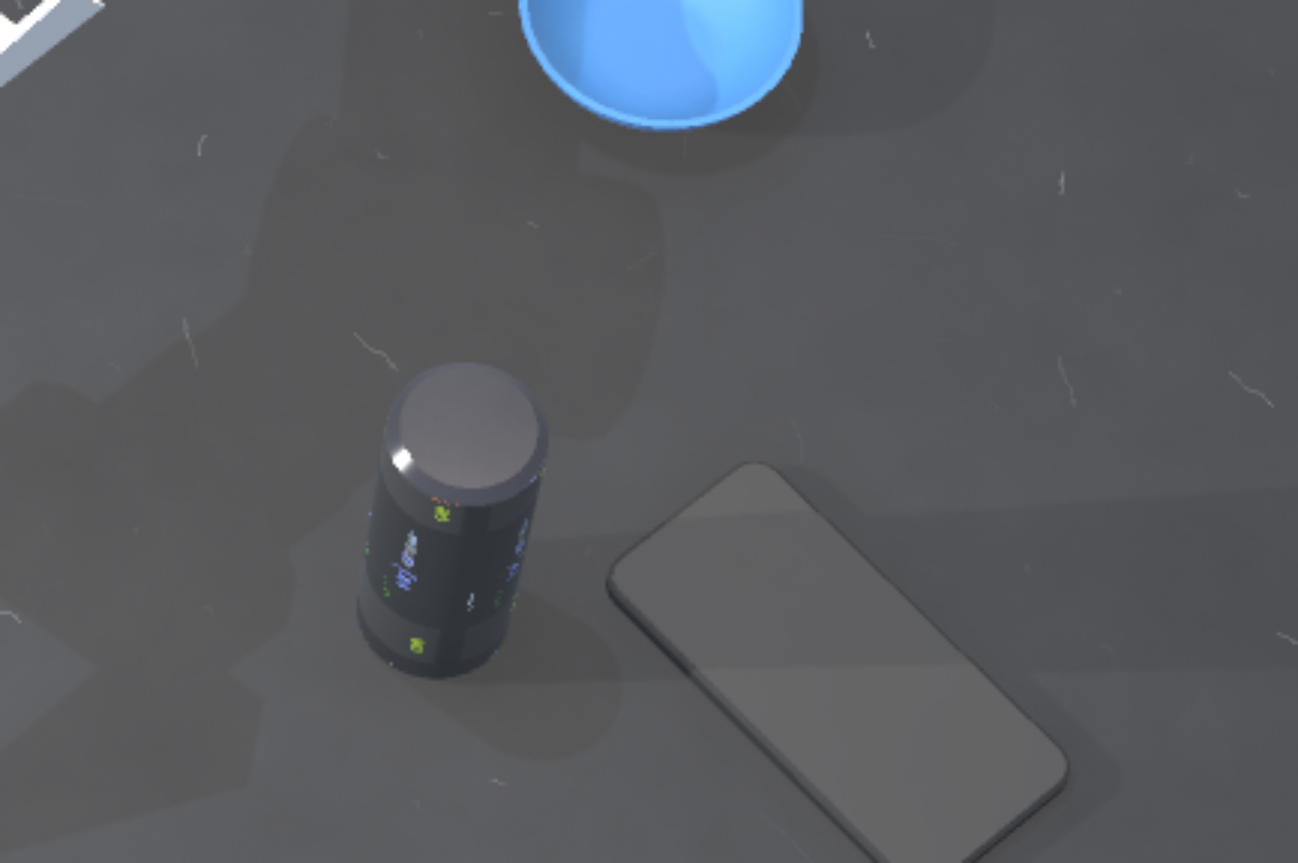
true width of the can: 0.05 metres.
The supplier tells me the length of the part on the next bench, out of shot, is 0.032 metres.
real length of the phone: 0.16 metres.
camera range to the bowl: 2.2 metres.
